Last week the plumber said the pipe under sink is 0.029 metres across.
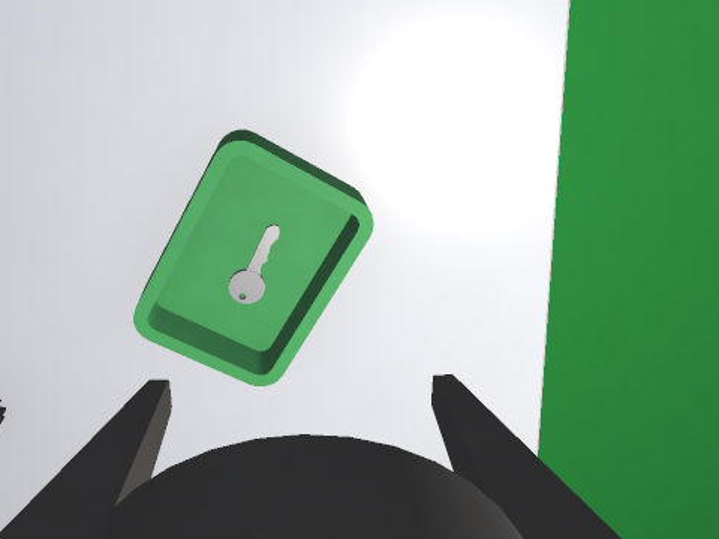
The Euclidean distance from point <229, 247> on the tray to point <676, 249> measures 0.999 metres.
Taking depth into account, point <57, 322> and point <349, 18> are 0.227 metres apart.
